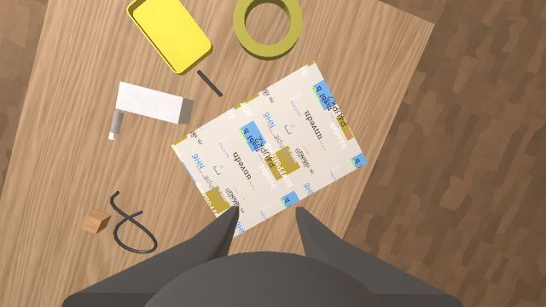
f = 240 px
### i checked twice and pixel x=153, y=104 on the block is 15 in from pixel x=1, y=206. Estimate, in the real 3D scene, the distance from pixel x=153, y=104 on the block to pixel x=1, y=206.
15 in

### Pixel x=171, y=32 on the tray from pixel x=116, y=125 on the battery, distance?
around 8 in

